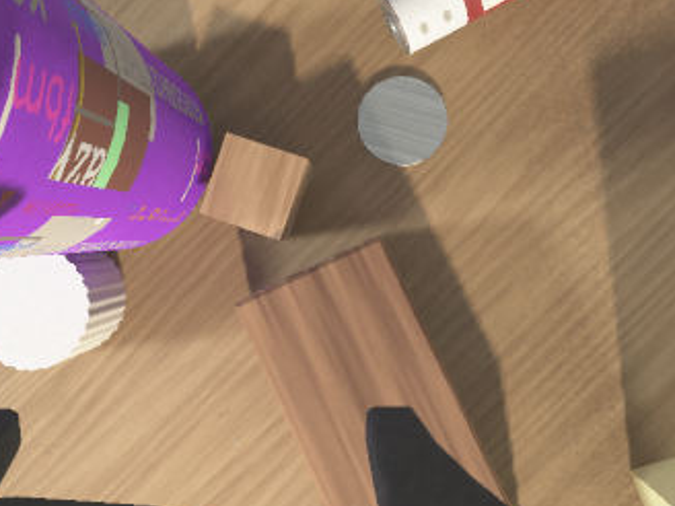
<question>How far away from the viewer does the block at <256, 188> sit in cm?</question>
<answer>18.2 cm</answer>
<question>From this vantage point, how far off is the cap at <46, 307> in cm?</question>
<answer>17.7 cm</answer>
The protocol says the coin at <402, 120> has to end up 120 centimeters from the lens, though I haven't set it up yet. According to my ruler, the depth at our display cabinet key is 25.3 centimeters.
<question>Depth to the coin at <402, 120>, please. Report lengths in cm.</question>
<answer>20 cm</answer>
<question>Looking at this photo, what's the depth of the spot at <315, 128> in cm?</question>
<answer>20.2 cm</answer>
